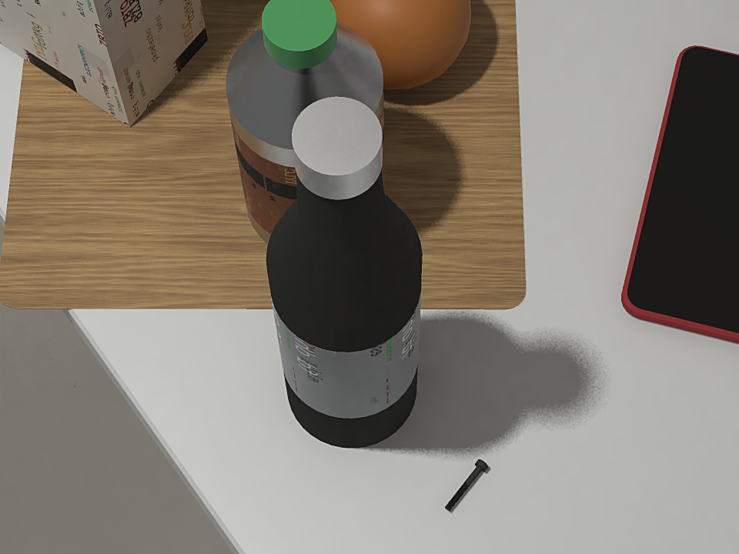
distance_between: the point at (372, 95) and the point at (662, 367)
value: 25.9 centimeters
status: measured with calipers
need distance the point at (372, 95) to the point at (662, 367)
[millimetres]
259 millimeters
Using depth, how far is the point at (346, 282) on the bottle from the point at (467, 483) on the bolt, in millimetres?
about 227 millimeters
